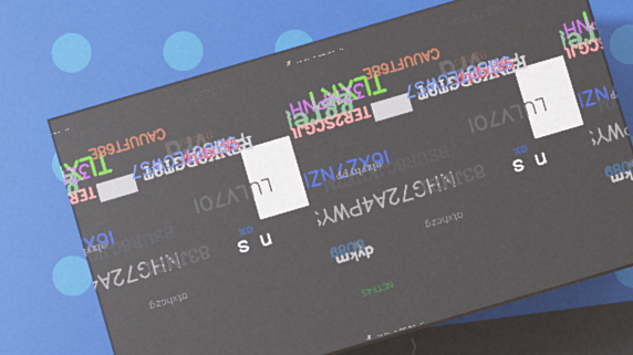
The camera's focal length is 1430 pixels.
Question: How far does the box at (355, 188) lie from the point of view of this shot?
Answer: 33.8 cm

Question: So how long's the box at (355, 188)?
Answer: 13.1 cm

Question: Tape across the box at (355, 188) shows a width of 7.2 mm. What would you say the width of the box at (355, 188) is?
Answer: 7.2 mm can't be right. It looks like about 7.2 cm.

